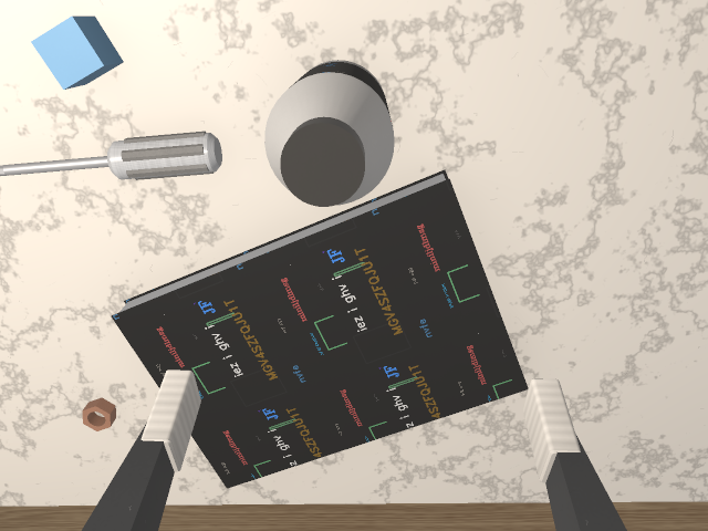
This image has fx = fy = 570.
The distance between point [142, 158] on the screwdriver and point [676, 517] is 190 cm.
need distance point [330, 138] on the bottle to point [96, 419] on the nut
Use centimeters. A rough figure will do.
31
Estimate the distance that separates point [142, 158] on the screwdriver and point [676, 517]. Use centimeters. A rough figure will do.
190
